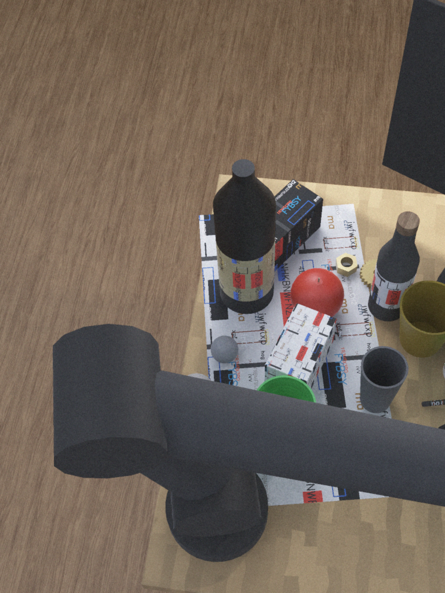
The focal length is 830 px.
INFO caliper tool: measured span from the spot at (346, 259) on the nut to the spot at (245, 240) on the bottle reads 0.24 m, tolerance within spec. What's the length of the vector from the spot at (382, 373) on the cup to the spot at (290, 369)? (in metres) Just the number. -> 0.123
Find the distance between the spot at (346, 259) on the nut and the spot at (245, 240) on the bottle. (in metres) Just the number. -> 0.24
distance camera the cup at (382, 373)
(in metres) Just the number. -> 1.074
